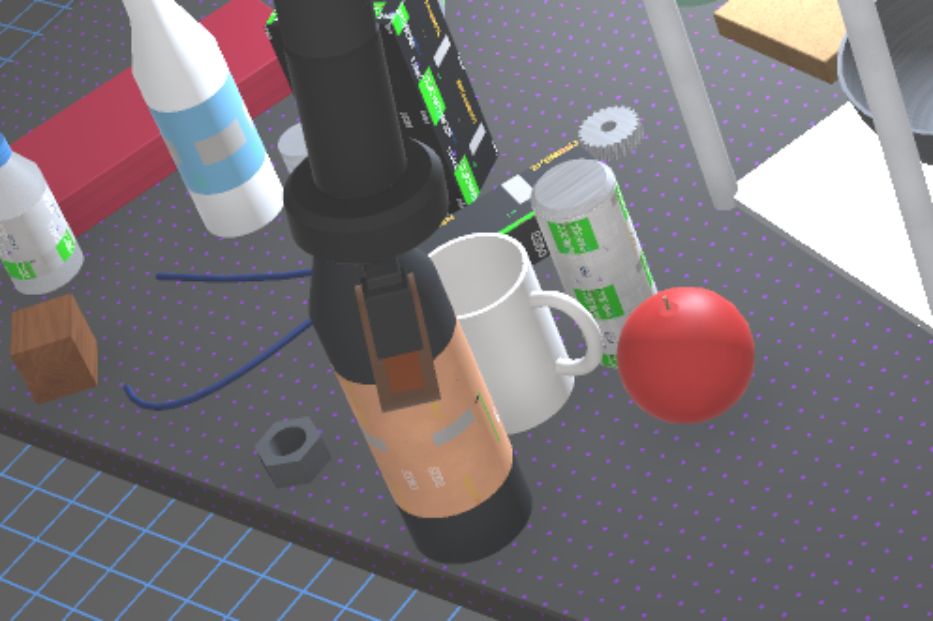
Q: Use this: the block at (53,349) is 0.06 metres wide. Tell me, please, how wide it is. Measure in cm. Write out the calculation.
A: Actual span ≈ 6.0 cm (from the question)
Answer: 6.0 cm
